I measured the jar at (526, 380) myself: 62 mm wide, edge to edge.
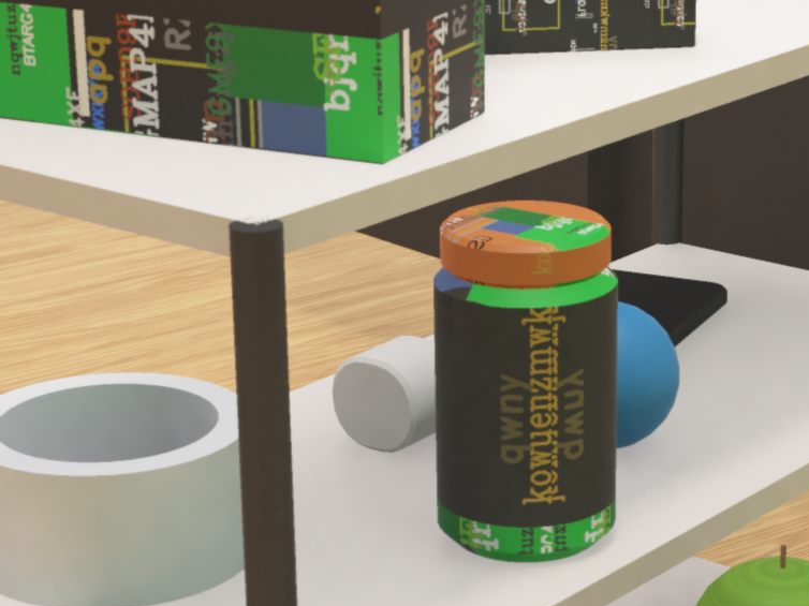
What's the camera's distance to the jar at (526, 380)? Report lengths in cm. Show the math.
Physical size ≈ 6.2 cm (from the question)
Opposite edges: (435, 381), (616, 381)
Size in the image = 616 - 435 = 181 px
Focal length ≈ 2520 px
Depth = focal length · physical size / size in the image = 2520 · 6.2 / 181 = 86.3 cm
